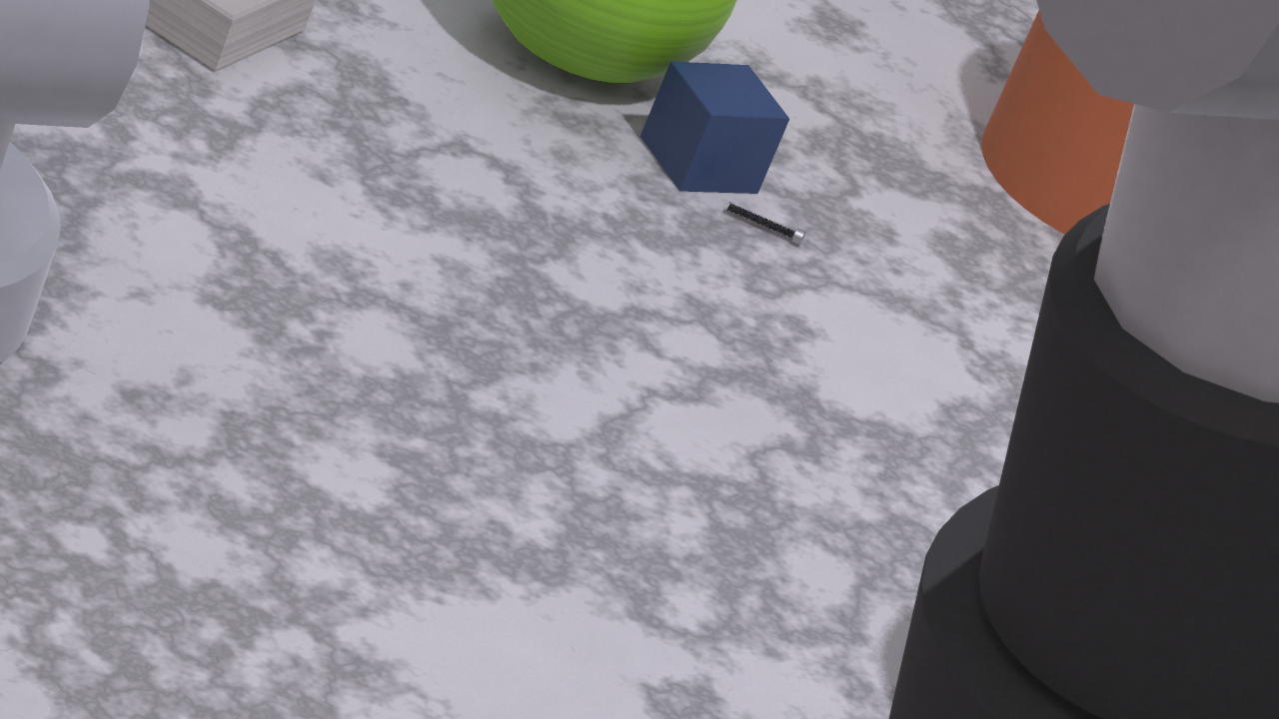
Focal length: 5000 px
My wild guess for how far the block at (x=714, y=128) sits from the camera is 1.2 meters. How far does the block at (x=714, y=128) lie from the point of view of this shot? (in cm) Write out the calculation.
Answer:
True size ≈ 3.8 cm
Edges: (653, 103), (774, 152)
Size in pixels = √((774 − 653)² + (152 − 103)²) = 131 px
Distance = focal length × true size / size in pixels = 5000 × 3.8 / 131 = 145.0 cm
